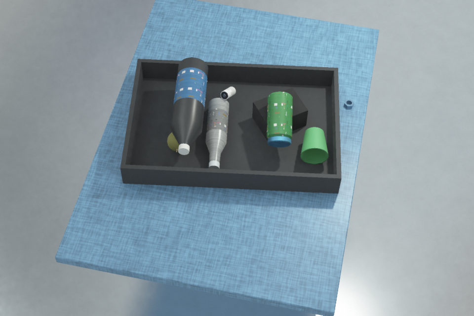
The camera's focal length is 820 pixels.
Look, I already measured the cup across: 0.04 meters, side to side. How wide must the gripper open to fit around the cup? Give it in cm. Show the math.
Actual size ~ 4.0 cm (from the question)
There's nothing to calculate: the width is 4.0 cm.
